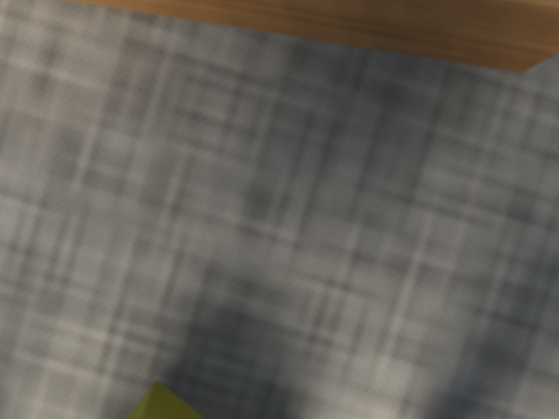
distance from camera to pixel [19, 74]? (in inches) ~5.4 inches.
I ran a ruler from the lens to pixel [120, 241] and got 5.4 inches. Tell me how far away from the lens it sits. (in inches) 5.4 inches.
